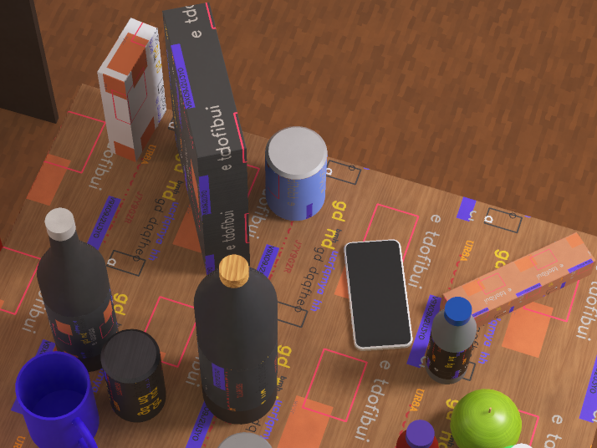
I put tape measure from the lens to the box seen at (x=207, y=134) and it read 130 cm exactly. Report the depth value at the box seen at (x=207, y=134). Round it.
130 cm
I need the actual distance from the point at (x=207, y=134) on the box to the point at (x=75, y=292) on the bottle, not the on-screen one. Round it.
approx. 16 cm
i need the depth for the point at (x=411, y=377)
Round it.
approx. 142 cm
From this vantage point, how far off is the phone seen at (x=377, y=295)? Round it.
approx. 145 cm
